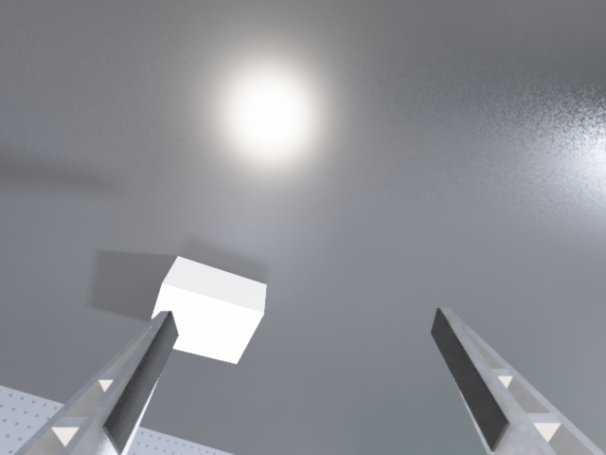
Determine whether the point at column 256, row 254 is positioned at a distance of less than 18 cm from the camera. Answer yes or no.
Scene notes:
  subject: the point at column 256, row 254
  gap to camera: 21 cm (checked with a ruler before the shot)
No
